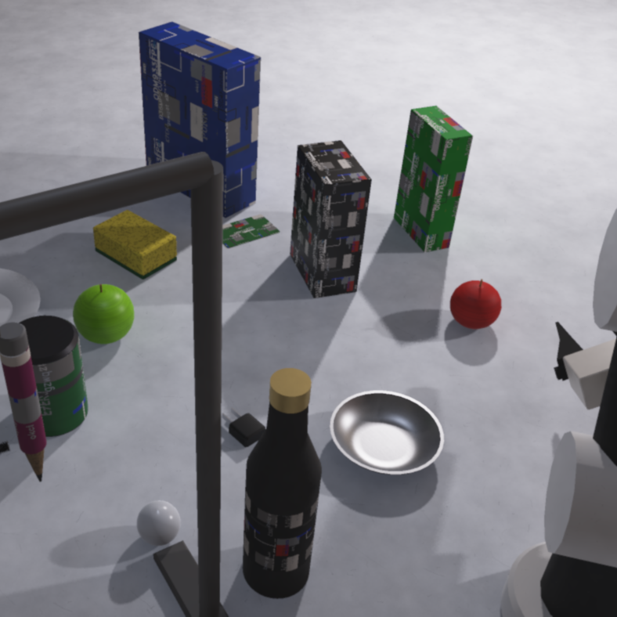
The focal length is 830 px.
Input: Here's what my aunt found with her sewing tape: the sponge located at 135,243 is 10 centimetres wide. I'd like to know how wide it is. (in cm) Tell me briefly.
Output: 10 centimetres wide.
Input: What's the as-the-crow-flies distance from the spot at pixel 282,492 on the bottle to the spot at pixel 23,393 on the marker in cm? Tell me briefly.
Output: 36 centimetres
